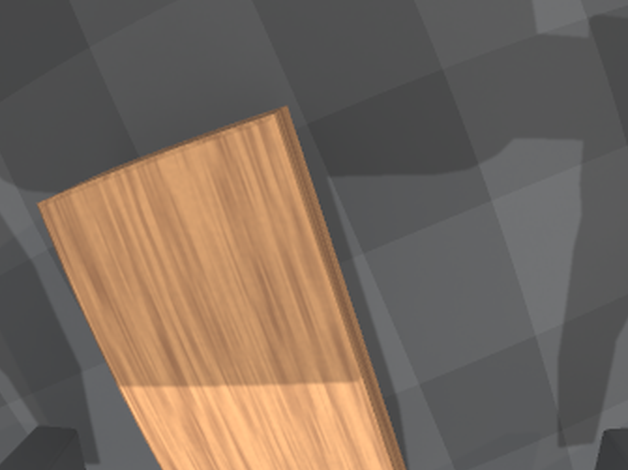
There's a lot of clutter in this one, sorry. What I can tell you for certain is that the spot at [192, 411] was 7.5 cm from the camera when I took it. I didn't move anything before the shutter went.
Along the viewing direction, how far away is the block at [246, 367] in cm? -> 7.3 cm
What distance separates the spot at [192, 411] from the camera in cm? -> 7.5 cm
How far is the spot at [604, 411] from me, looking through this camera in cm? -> 10.9 cm
